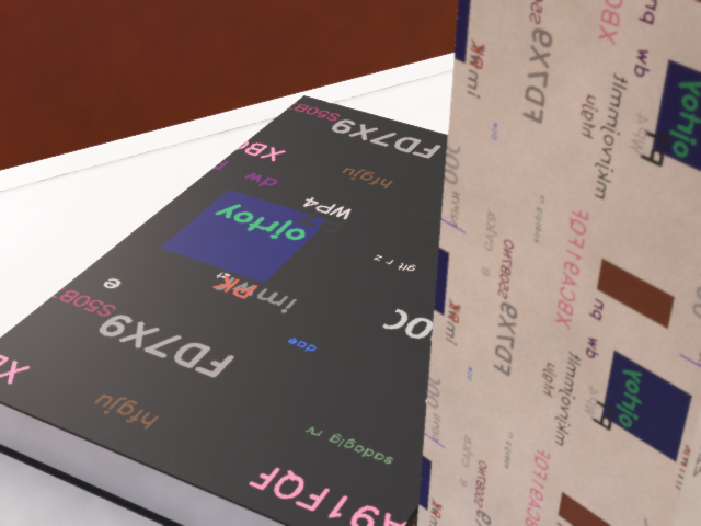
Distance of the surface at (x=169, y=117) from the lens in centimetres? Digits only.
114.6

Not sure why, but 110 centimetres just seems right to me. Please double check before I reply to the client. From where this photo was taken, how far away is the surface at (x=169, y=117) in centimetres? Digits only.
114.6

